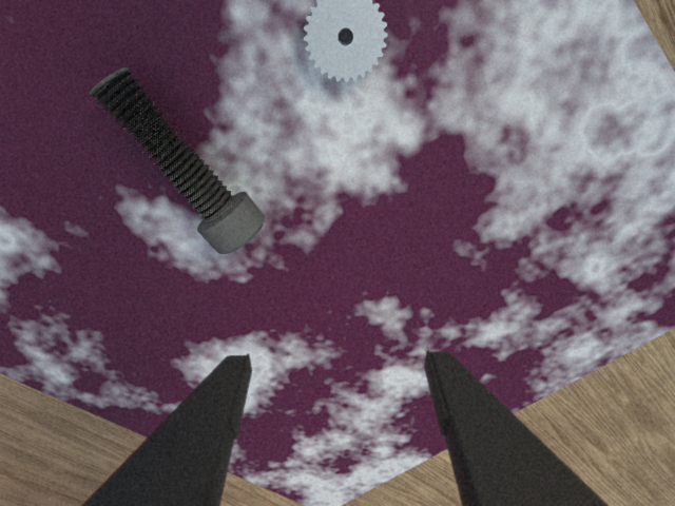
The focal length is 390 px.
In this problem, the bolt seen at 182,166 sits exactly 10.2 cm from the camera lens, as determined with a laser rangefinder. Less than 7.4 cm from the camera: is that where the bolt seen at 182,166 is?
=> nope
